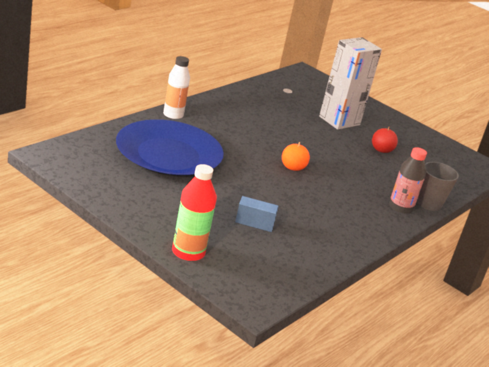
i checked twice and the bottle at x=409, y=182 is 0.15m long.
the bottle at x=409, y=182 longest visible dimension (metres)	0.15
